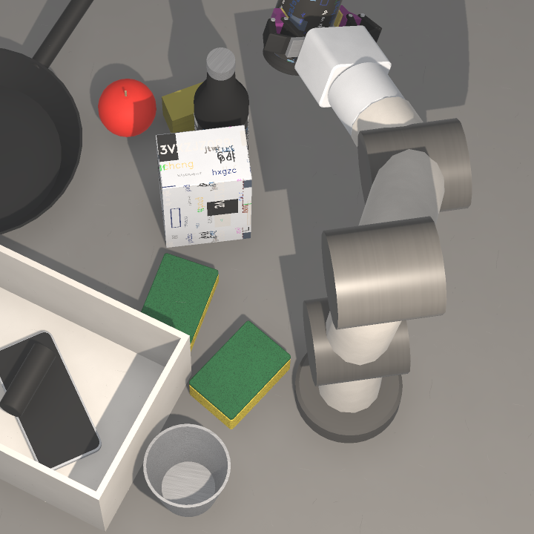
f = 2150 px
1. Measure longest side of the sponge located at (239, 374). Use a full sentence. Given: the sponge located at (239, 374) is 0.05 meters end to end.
The true length of the sponge located at (239, 374), not its pixel size, is 0.05 meters.
